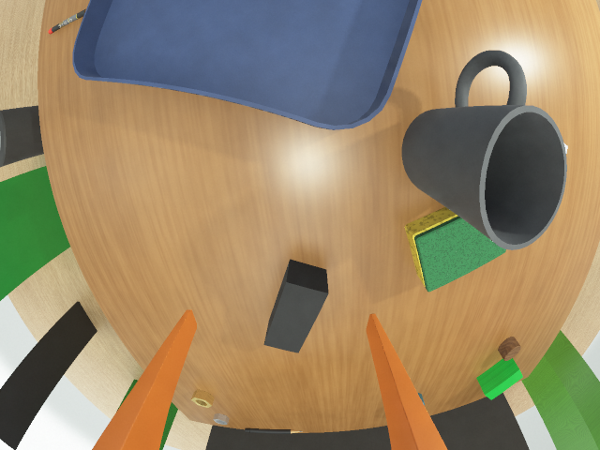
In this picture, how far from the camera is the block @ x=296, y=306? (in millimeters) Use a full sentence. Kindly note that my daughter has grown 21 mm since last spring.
The block @ x=296, y=306 is at a depth of 182 mm.

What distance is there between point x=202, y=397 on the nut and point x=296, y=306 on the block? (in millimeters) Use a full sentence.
In the real scene, point x=202, y=397 on the nut and point x=296, y=306 on the block are separated by 284 mm, point to point.

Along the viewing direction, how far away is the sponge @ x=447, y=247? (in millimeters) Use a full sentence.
The range from the camera to the sponge @ x=447, y=247 is 163 mm.

